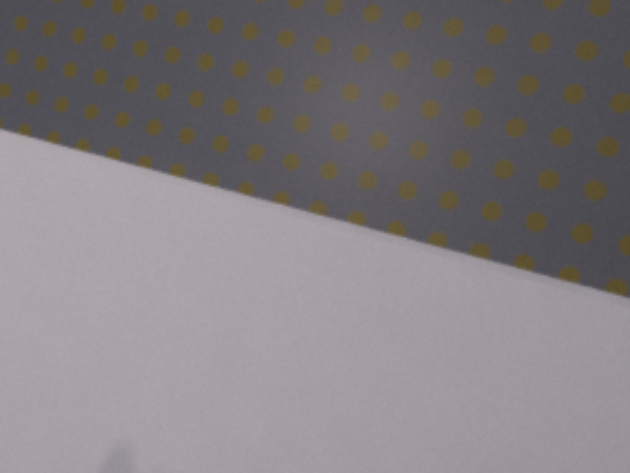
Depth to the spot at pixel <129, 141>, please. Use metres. Approx. 1.17 meters.
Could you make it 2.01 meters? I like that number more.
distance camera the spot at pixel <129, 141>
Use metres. Approx. 1.17 meters.
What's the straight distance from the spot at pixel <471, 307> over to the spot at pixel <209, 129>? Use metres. Approx. 0.96 meters.
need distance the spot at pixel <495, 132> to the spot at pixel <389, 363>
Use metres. Approx. 0.88 meters.
